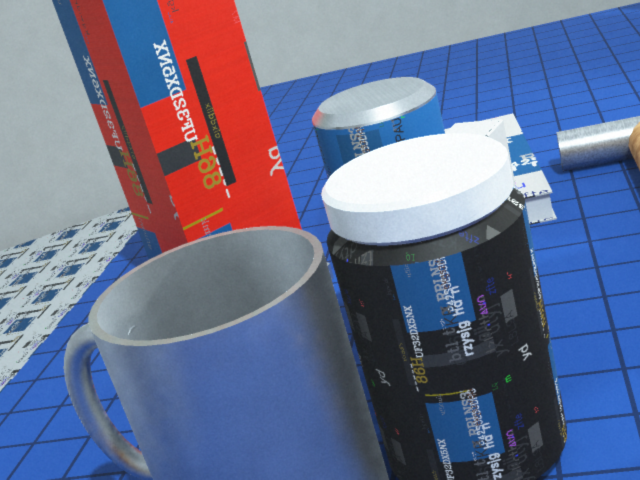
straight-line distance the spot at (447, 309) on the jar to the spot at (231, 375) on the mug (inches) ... 2.9
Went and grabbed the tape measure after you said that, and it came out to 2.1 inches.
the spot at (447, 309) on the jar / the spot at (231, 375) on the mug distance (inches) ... 2.1
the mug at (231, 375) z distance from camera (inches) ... 7.6
